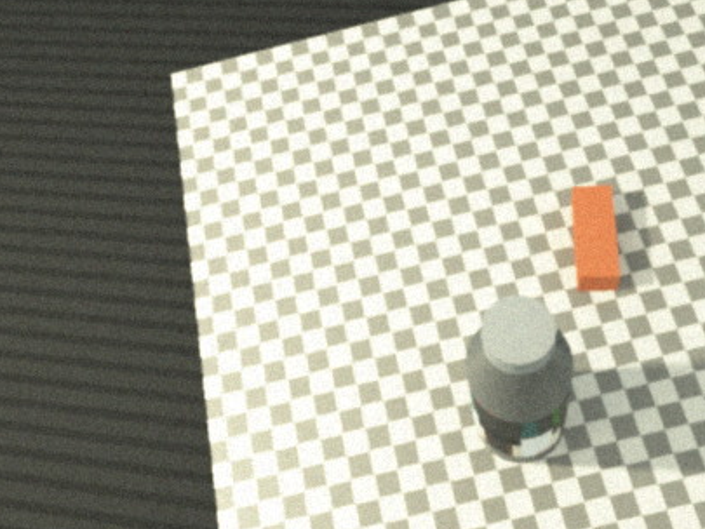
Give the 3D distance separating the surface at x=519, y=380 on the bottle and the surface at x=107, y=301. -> 28.8 cm
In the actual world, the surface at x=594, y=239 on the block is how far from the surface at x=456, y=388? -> 11.4 cm
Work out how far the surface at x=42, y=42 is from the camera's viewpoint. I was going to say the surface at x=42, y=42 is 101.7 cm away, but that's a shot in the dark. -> 65.1 cm
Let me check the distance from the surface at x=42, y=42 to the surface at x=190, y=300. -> 25.8 cm
